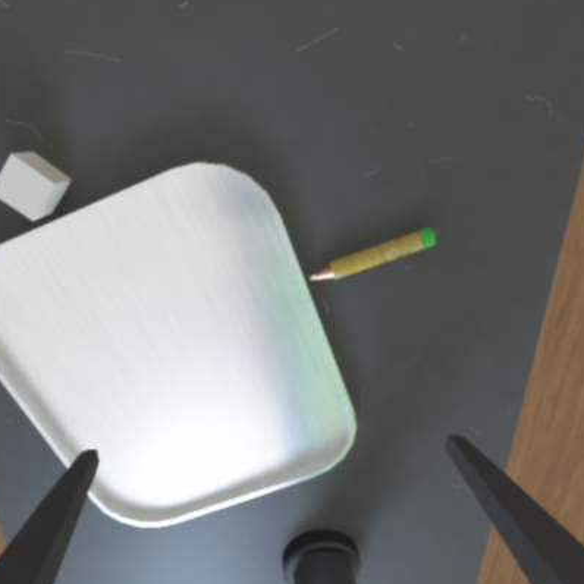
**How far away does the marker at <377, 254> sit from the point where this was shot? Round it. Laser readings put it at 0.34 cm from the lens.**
That 0.34 cm doesn't fit this picture. I'd estimate 0.34 m.

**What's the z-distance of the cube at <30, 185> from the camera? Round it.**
0.27 m

